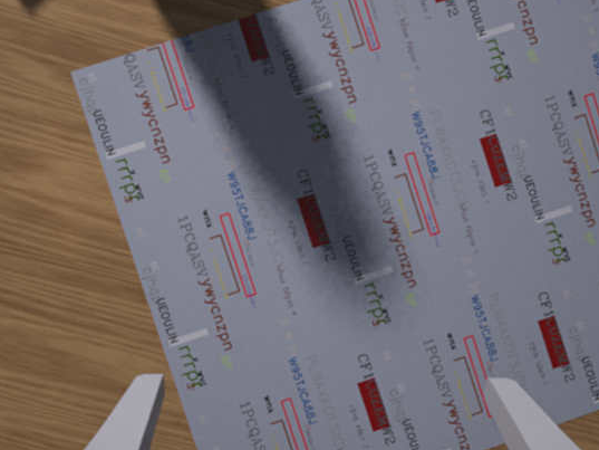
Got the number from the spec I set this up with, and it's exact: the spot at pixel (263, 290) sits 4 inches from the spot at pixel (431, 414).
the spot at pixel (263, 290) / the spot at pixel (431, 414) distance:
4 inches
